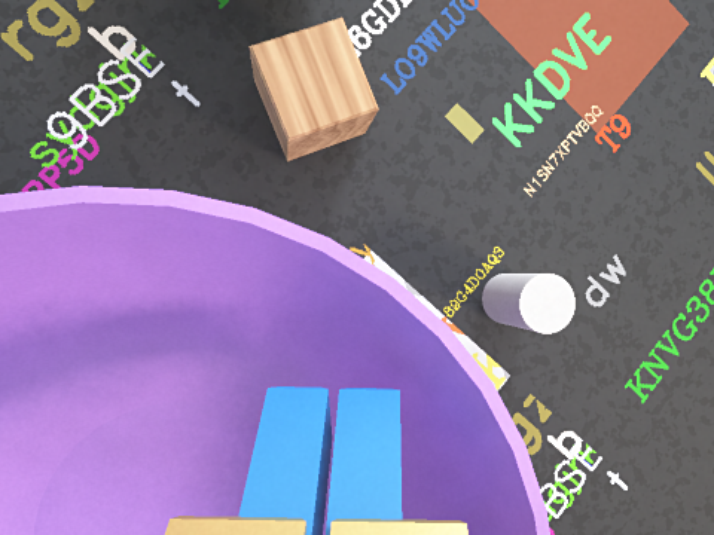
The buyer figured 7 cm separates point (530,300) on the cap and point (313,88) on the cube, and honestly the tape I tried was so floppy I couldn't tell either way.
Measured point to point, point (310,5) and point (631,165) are 12 cm apart.
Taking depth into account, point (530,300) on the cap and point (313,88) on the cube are 8 cm apart.
